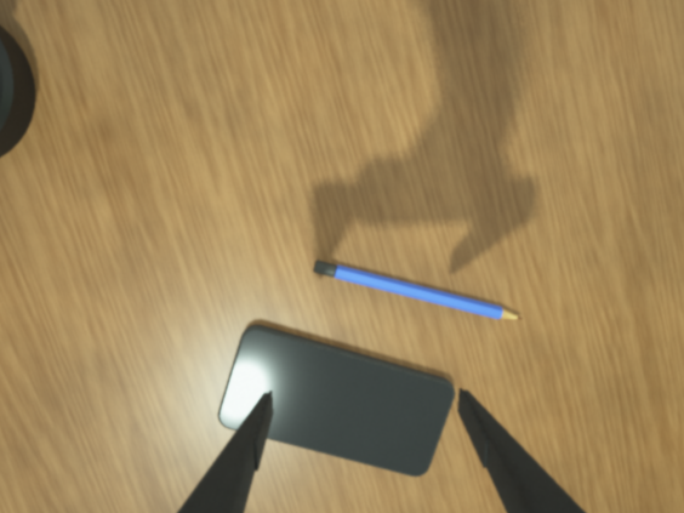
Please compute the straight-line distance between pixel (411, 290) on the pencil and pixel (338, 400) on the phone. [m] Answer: That's roughly 0.085 m.
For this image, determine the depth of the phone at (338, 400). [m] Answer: About 0.256 m.
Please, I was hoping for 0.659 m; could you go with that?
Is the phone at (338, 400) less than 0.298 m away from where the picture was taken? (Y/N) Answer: Y.
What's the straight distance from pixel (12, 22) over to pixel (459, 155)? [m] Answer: roughly 0.27 m
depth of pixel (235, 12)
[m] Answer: Close to 0.237 m.
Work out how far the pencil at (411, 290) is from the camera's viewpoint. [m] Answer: Roughly 0.251 m from the viewpoint.
